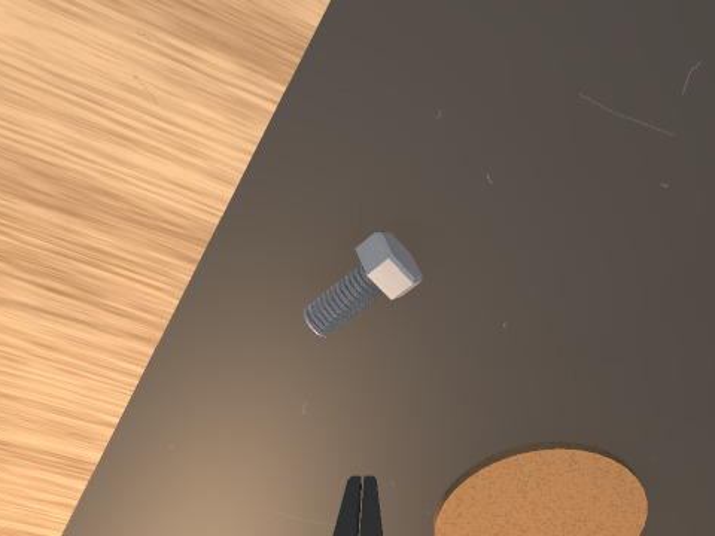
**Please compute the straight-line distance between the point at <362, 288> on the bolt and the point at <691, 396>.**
5.4 in

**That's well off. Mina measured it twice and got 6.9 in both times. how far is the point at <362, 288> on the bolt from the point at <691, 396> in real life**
6.9 in

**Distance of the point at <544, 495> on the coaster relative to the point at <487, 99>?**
8.1 in

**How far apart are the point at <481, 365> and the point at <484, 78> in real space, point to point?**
4.9 in

